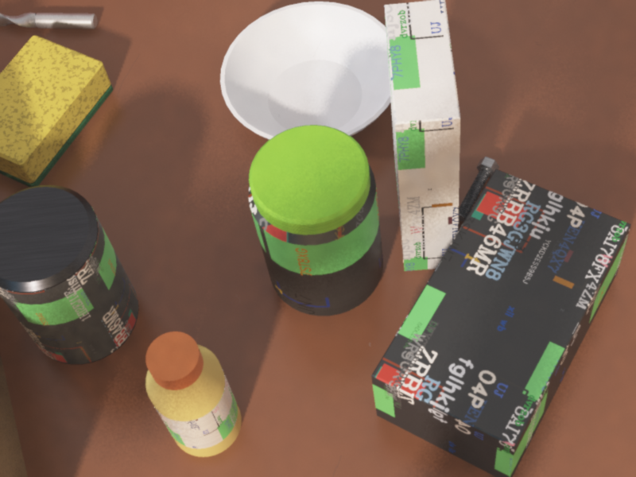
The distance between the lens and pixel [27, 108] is 791 mm.
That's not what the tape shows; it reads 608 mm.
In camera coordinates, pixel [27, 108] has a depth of 608 mm.
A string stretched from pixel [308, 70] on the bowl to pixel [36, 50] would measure 158 mm.
